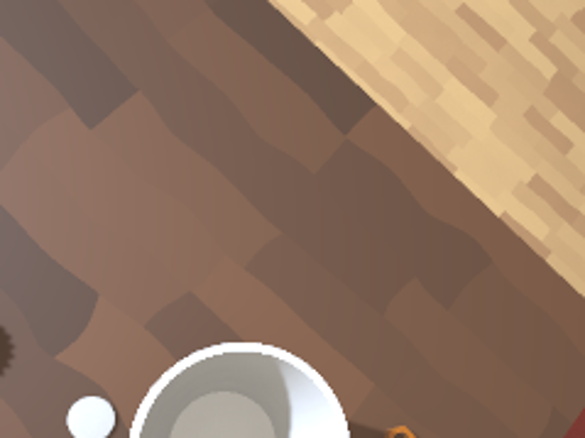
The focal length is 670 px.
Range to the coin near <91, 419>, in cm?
28.5
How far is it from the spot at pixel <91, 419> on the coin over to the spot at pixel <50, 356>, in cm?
3.4
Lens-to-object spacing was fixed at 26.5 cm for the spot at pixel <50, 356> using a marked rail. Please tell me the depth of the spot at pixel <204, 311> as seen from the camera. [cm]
28.2
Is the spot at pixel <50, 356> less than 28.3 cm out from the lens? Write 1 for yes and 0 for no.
1
